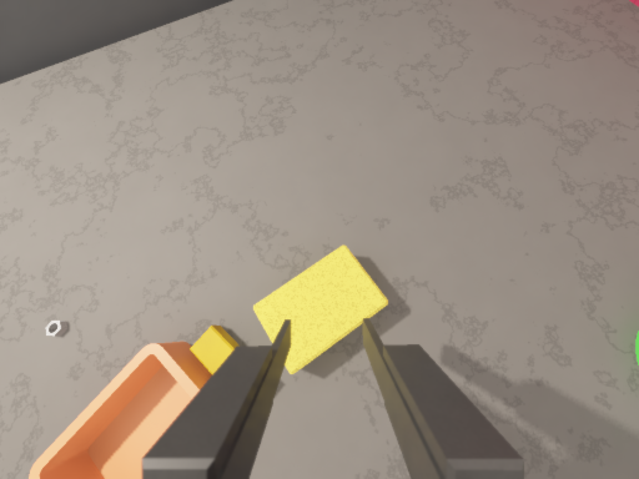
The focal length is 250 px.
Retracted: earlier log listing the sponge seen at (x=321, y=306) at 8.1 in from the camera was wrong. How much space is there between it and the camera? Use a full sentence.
Along the camera's viewing axis, the sponge seen at (x=321, y=306) is 7.7 in out.
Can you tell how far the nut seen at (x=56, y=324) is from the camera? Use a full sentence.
The depth of the nut seen at (x=56, y=324) is 9.2 in.
